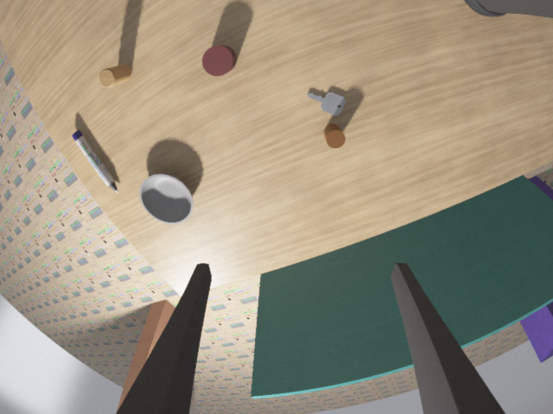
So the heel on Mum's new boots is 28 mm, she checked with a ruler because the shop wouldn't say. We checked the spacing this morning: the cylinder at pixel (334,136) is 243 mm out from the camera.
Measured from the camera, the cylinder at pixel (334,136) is 243 mm away.
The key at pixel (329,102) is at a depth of 241 mm.
